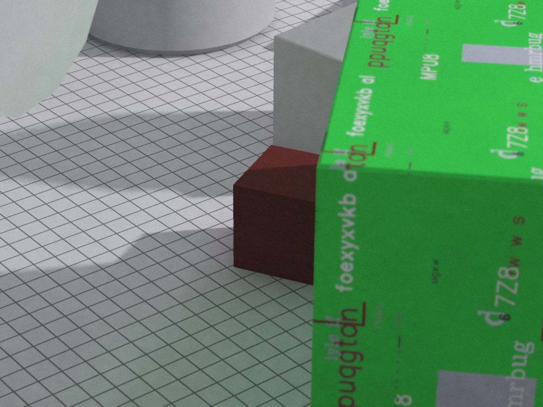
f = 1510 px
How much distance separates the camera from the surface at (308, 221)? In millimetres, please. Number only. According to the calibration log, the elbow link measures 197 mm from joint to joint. 549
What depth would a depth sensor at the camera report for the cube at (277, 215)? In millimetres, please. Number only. 554
